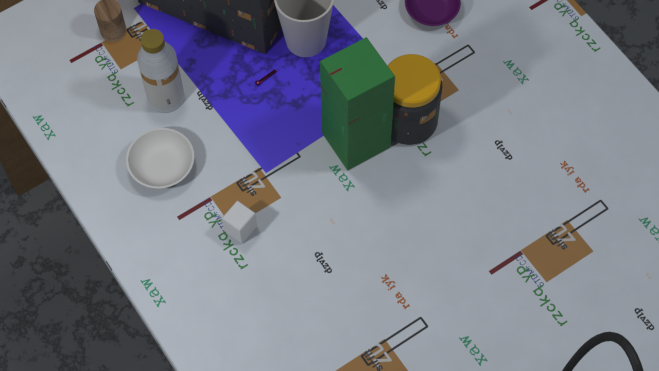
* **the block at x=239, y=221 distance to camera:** 5.6 feet
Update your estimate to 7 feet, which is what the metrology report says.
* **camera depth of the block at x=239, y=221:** 7 feet
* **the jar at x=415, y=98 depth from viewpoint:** 7 feet
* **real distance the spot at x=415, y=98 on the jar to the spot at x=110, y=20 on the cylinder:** 1.9 feet
